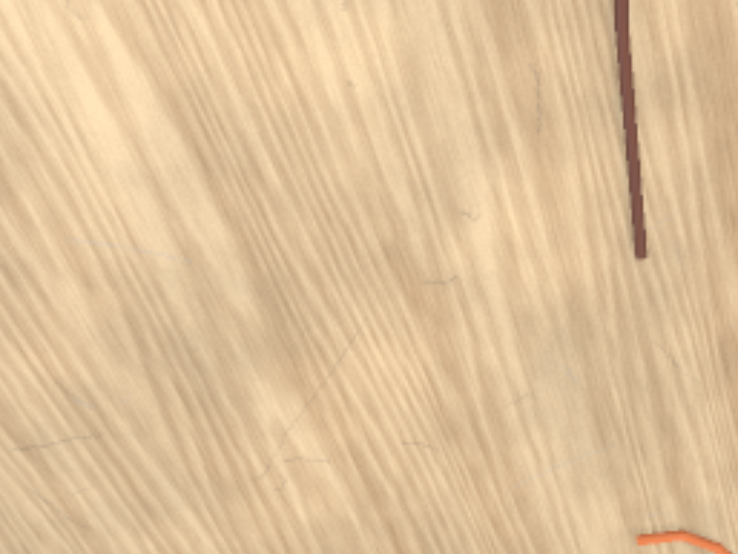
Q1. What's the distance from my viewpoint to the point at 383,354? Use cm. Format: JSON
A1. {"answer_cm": 36.9}

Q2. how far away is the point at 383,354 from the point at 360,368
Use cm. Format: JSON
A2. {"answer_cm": 0.8}

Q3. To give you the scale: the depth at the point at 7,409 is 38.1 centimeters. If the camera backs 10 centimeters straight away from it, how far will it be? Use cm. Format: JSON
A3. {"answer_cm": 48.1}

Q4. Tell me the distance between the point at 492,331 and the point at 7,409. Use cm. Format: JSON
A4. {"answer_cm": 13.4}

